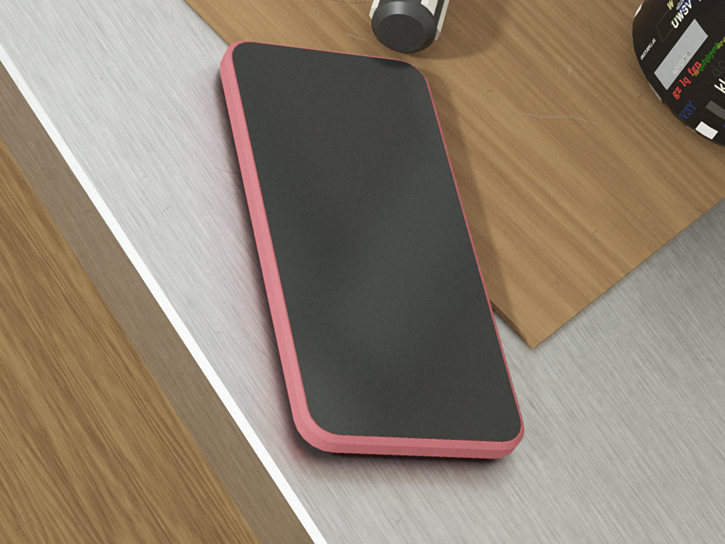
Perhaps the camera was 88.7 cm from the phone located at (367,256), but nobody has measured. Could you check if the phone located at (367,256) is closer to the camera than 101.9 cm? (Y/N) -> Y
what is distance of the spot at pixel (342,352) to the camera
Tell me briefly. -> 66.5 cm, roughly.
